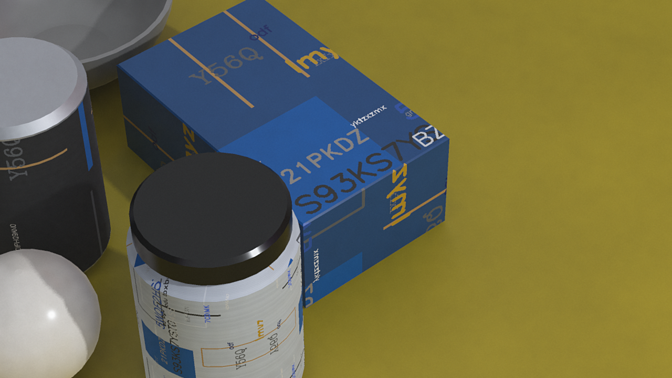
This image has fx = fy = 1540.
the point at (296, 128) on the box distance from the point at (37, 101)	13.4 centimetres
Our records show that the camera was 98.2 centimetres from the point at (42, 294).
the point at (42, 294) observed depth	98.2 centimetres
